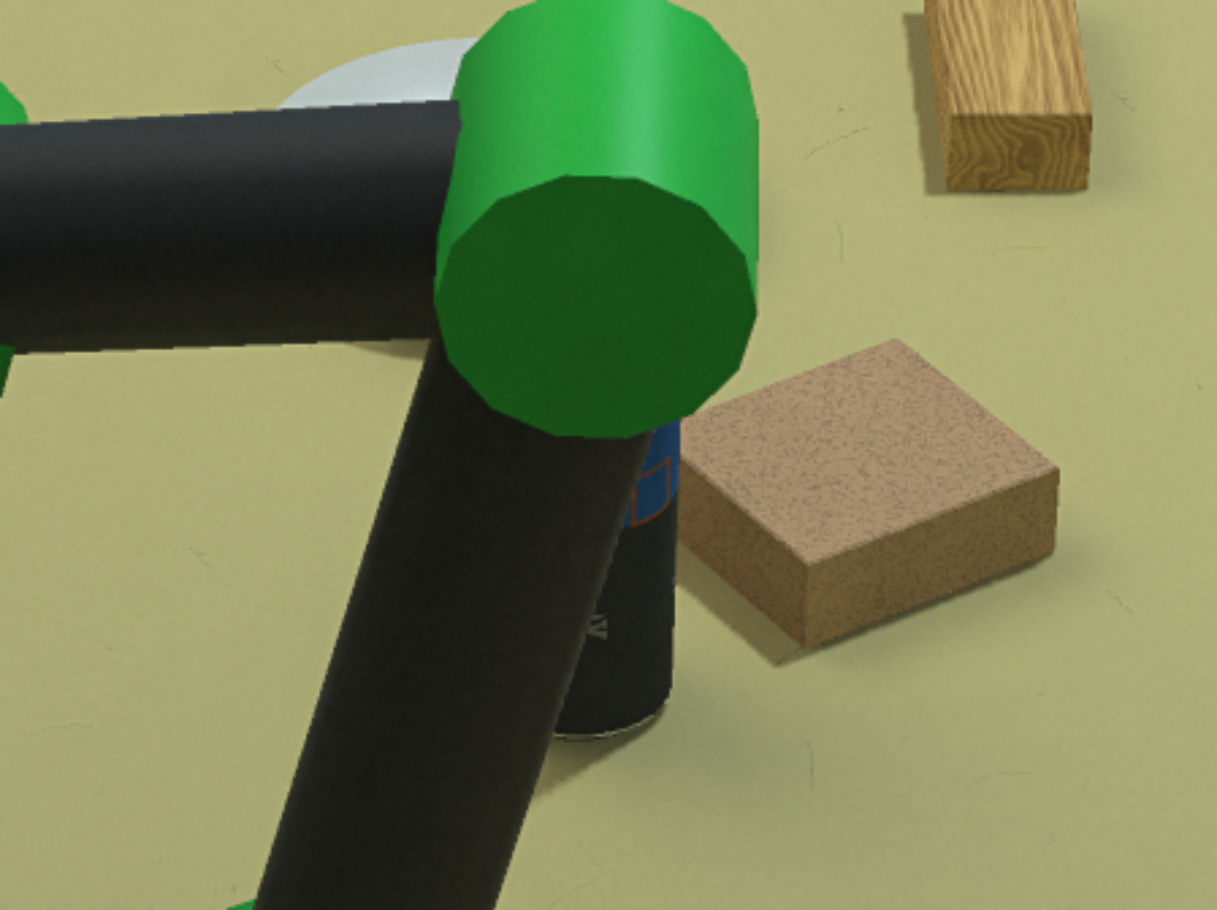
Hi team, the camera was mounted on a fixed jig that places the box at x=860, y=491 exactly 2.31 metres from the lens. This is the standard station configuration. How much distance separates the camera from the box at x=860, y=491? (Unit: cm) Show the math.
Distance: about 231.0 cm (your figure)
No estimate is needed, so the answer is 231.0 cm.
